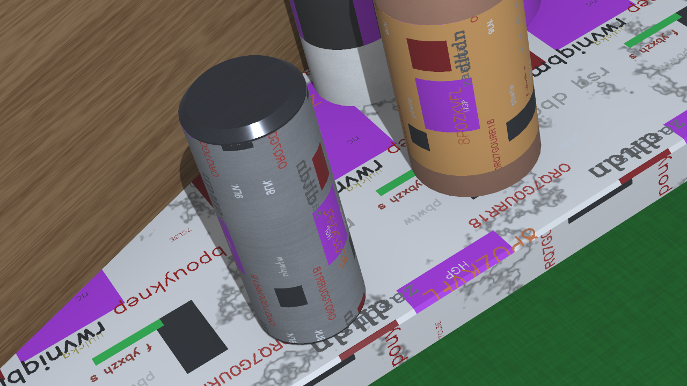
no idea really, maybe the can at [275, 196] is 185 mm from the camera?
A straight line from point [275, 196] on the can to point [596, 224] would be 189 mm long.
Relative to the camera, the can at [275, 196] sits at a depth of 498 mm.
